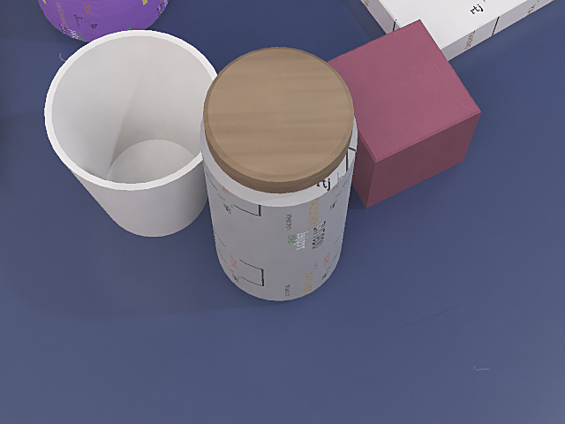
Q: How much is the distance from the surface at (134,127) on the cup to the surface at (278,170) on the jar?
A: Approximately 16.8 cm.
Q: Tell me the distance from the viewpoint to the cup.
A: Maybe 55.2 cm.
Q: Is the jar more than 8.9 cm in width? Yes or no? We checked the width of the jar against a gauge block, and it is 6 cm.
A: no
